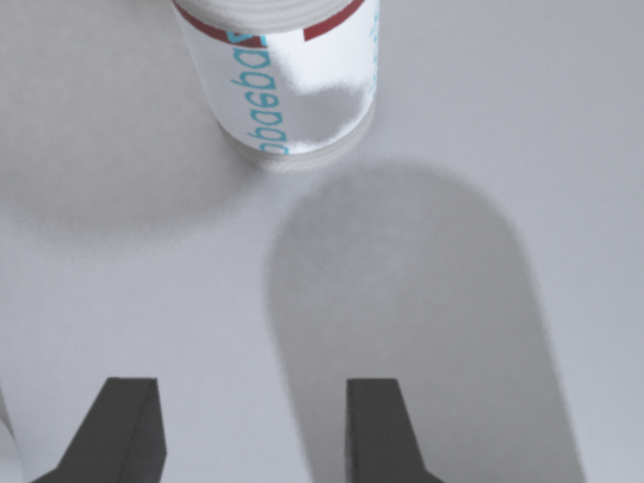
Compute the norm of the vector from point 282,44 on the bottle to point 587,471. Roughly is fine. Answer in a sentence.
Going straight from point 282,44 on the bottle to point 587,471 covers 16 cm.
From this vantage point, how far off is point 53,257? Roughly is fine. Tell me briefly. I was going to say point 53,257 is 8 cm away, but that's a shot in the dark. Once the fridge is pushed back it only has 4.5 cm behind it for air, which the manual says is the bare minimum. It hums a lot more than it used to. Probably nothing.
Point 53,257 is at a depth of 25 cm.
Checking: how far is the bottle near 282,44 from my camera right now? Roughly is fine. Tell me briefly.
The bottle near 282,44 is at a depth of 19 cm.
